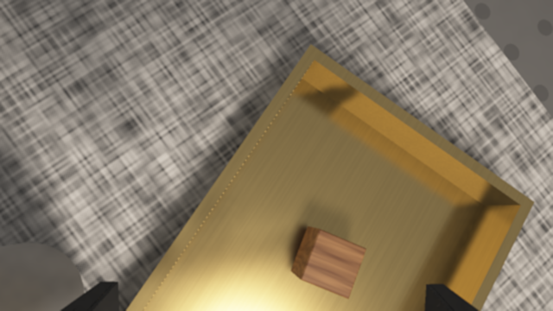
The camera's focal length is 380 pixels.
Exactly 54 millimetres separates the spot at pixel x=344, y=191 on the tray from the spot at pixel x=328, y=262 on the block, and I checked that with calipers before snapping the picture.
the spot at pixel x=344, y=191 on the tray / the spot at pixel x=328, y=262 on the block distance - 54 millimetres
